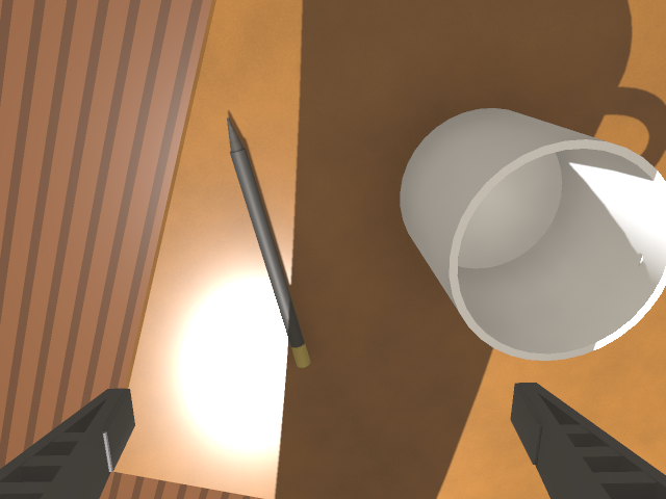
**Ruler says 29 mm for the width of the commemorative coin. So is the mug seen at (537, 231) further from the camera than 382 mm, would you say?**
No.

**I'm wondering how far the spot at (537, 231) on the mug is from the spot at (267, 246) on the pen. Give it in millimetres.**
135 mm.

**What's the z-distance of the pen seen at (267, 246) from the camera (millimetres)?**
280 mm.

